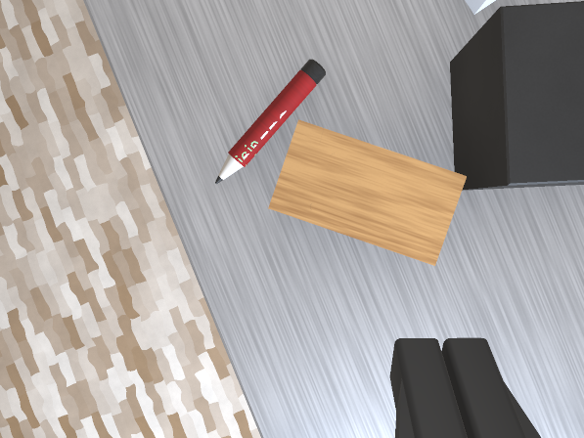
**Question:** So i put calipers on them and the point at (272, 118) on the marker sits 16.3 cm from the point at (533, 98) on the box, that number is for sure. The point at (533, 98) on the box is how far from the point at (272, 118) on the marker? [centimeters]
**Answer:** 16.3

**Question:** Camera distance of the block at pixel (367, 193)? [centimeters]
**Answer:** 29.9

